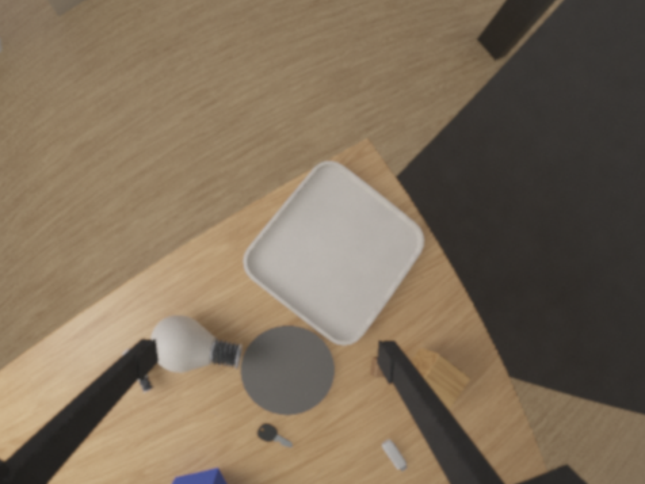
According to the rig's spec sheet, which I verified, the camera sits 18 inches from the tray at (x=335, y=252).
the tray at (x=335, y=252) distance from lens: 18 inches
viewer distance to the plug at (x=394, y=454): 17 inches
